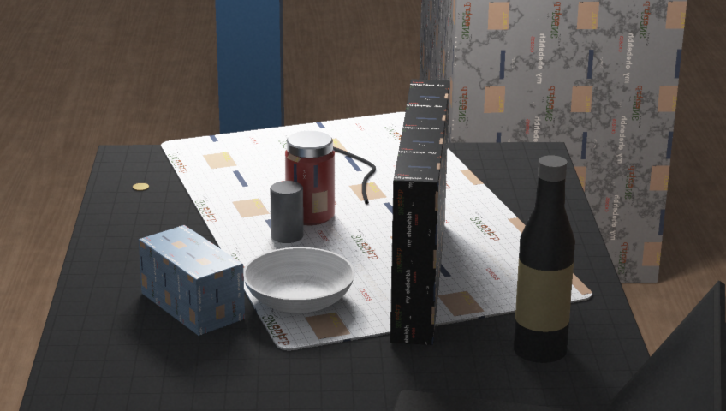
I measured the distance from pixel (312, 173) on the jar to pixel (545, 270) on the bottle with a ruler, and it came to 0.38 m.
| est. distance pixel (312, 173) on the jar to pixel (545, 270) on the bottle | 0.38 m |
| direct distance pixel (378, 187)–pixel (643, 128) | 1.01 m |
